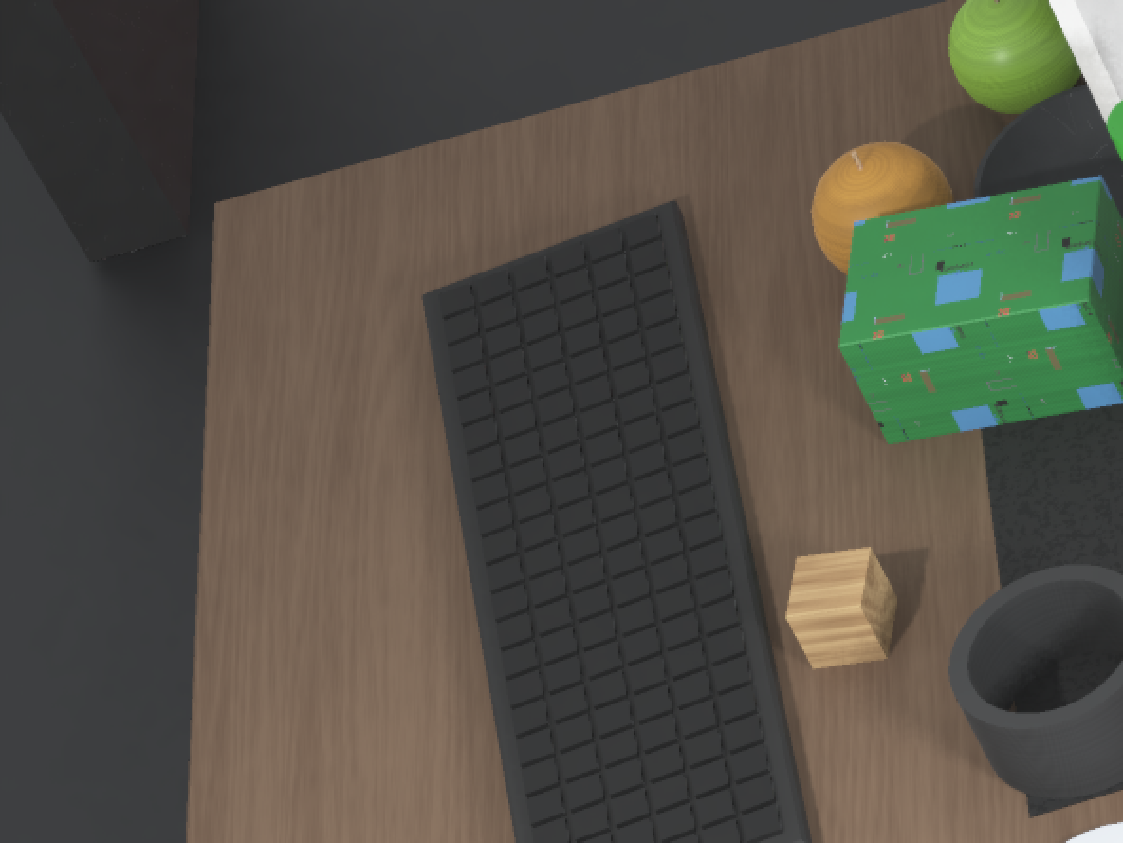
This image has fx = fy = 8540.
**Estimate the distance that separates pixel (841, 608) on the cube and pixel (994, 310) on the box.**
0.16 m

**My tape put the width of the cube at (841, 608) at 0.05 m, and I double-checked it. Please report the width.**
0.05 m

